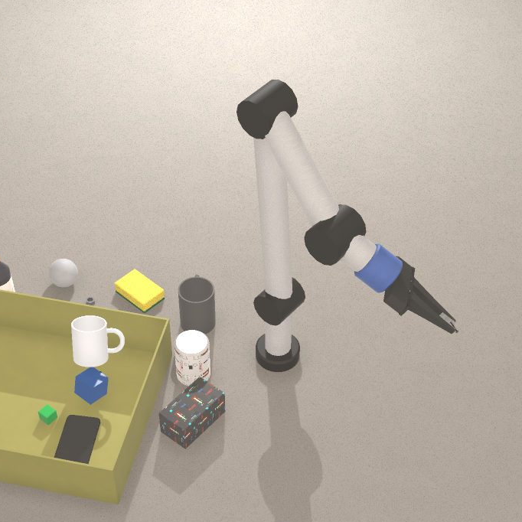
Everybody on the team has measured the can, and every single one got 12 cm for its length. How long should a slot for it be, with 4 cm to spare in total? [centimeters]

16

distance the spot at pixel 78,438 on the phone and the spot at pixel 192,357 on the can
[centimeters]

33

